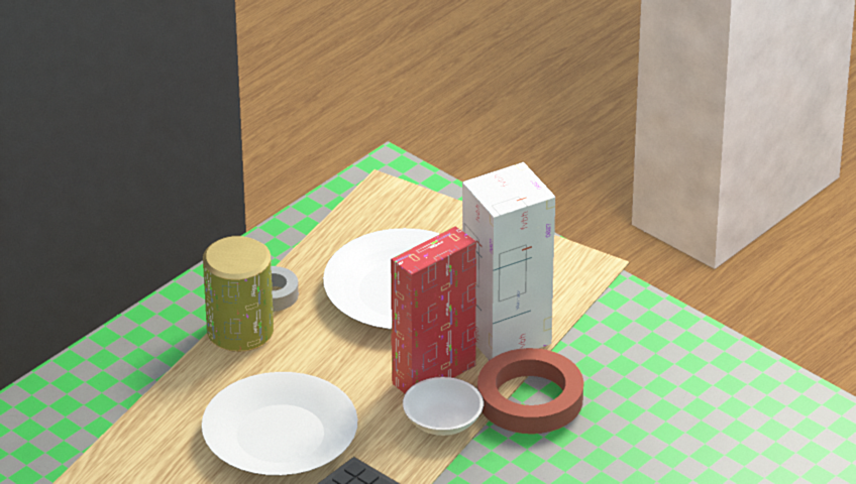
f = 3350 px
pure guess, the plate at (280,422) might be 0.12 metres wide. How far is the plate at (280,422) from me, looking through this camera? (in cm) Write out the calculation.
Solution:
Actual span ≈ 16.4 cm
Edges: (202, 423), (356, 423)
Span in pixels = 356 − 202 = 154 px
Depth = focal length × actual span / span in pixels = 3350 × 16.4 / 154 = 356.8 cm
